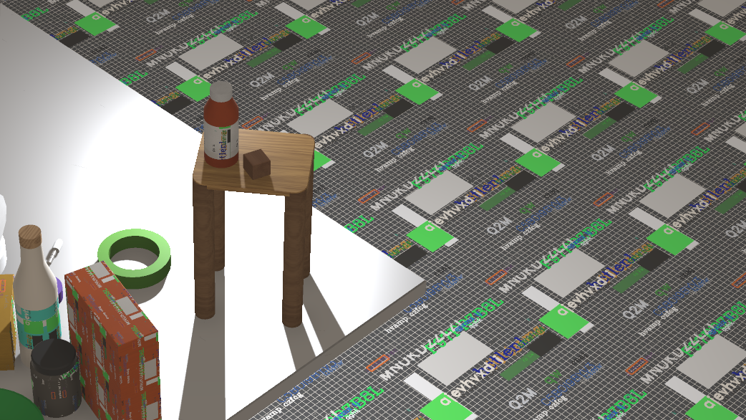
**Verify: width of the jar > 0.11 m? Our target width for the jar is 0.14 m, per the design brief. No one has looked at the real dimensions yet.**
Nope

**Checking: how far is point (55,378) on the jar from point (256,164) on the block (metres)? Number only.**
0.39

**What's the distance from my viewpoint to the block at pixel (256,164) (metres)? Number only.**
2.49

